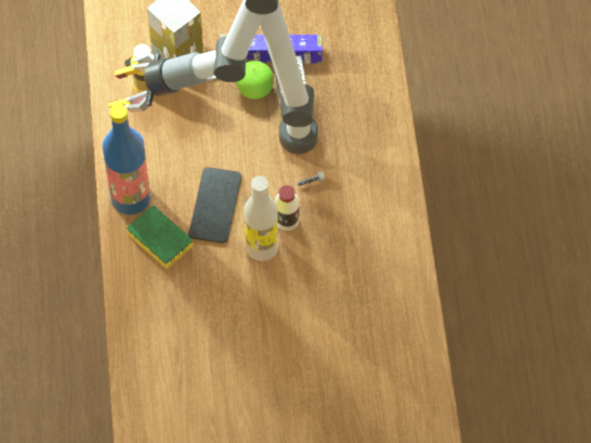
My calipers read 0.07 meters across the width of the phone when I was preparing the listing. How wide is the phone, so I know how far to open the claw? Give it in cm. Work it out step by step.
Real size = 7.0 cm (given)
Answer: 7.0 cm
